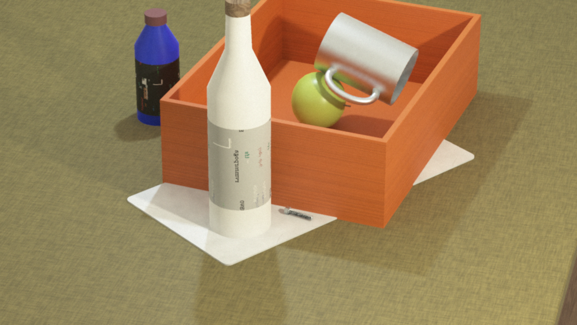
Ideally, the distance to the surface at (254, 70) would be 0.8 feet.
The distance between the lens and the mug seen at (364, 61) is 7.9 feet.
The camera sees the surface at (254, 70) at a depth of 7.1 feet.
